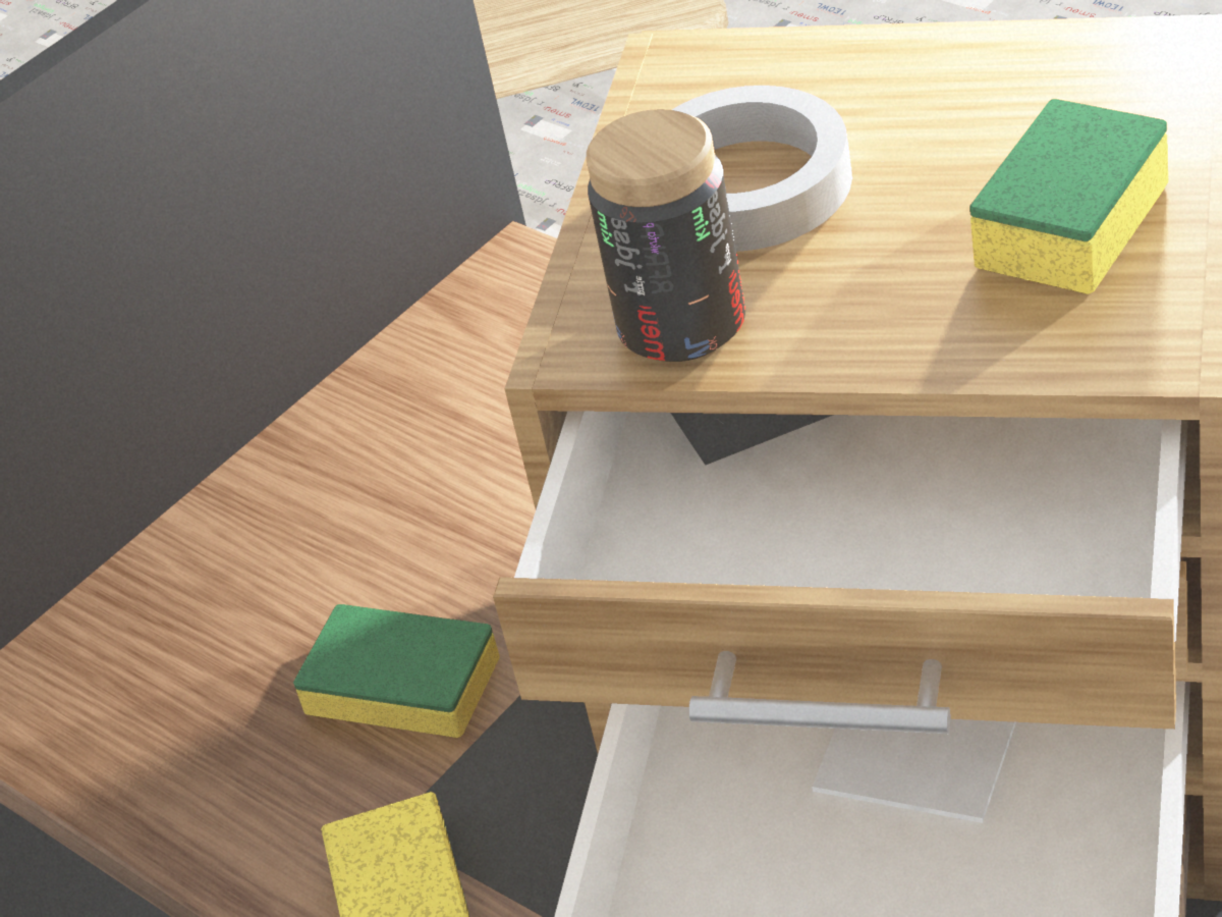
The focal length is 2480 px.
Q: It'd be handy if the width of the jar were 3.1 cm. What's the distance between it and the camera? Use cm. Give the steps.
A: Physical span ≈ 5.9 cm
Opposite edges: (599, 246), (730, 224)
Apparent span = √((730 - 599)² + (246 - 224)²) = 133 px
Depth = focal length × physical span / apparent span = 2480 × 5.9 / 133 = 110.0 cm
